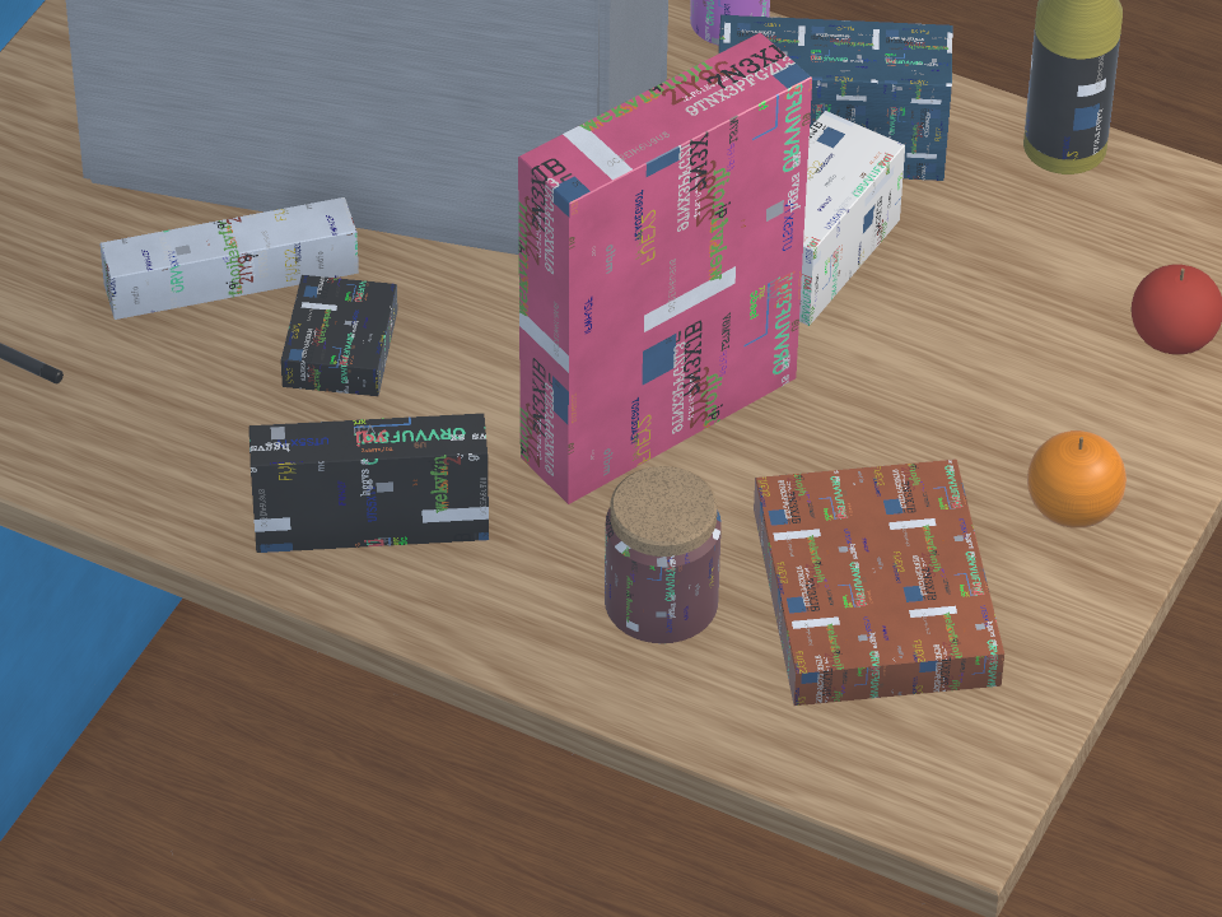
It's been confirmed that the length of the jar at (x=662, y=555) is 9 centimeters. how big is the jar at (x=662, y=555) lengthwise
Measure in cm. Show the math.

Physical size = 9.0 cm (as stated)
There's nothing to calculate: the length is 9.0 cm.
